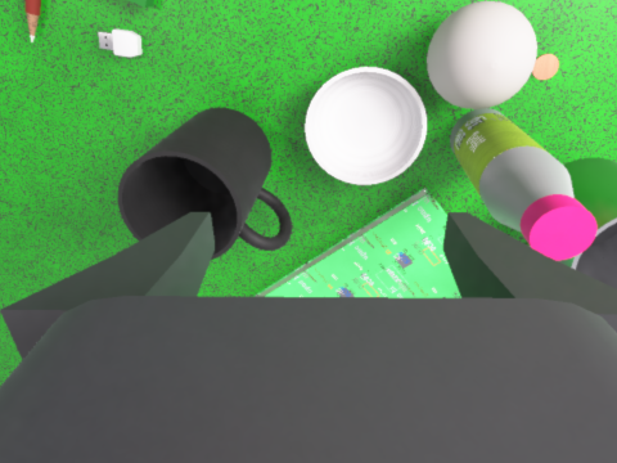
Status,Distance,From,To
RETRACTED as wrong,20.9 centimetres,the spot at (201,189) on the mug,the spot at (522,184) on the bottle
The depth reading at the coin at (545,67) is 28.9 centimetres.
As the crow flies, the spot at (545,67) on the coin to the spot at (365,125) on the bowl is 13.5 centimetres.
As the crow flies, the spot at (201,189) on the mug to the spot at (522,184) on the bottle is 25.3 centimetres.
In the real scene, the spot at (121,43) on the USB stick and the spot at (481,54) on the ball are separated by 25.4 centimetres, point to point.
